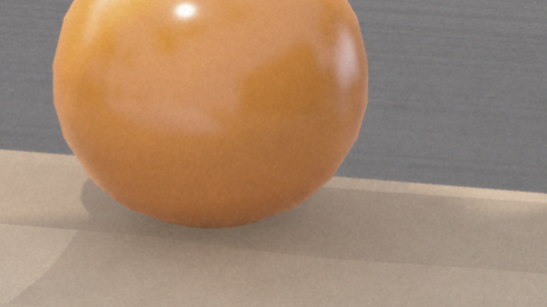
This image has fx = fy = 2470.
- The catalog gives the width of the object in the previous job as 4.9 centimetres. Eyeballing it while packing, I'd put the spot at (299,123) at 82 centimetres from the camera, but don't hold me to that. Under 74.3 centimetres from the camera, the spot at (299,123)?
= Yep
